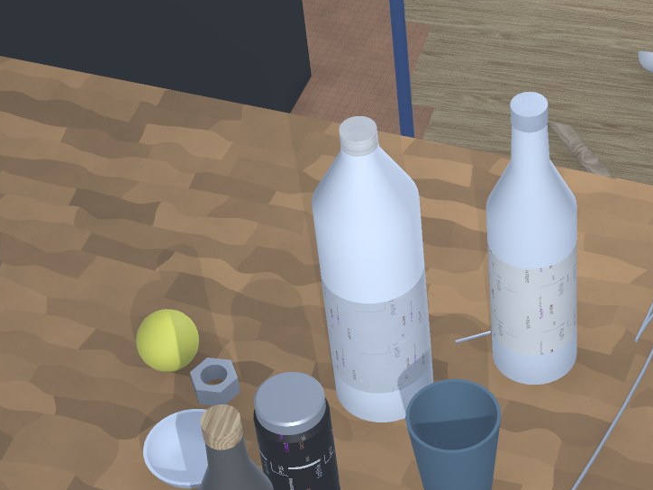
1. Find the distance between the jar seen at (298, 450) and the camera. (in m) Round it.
Roughly 1.6 m
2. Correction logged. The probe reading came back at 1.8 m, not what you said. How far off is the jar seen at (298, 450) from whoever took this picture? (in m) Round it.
1.8 m
